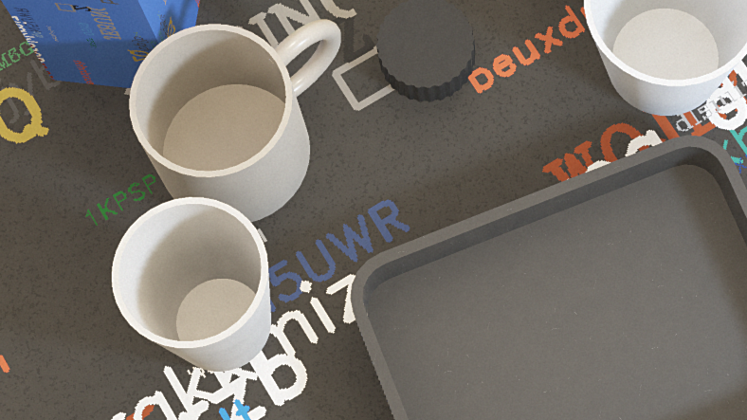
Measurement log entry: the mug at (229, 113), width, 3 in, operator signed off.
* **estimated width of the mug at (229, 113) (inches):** 3
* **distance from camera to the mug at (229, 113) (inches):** 38
